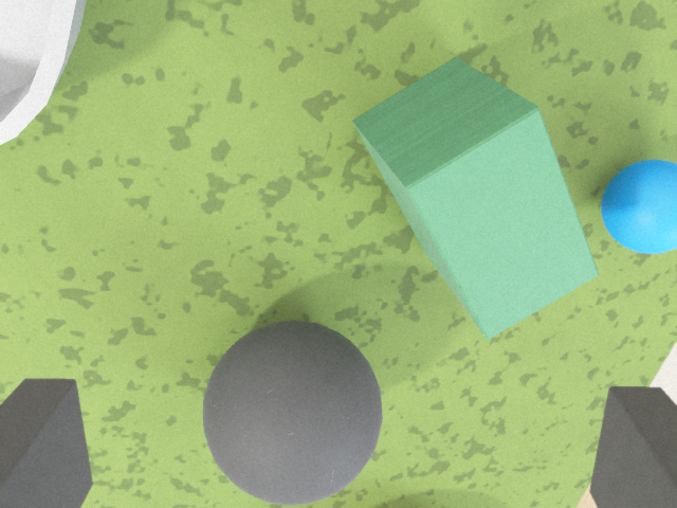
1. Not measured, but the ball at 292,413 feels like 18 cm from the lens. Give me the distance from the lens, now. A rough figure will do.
roughly 23 cm
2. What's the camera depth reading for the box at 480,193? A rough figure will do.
roughly 20 cm
